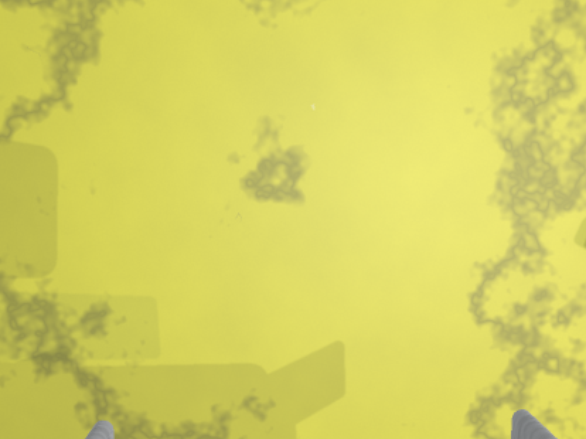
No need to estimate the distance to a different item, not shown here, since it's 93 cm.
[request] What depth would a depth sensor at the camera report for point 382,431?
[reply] Approximately 23 cm.
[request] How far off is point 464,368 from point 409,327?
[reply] Somewhere around 3 cm.
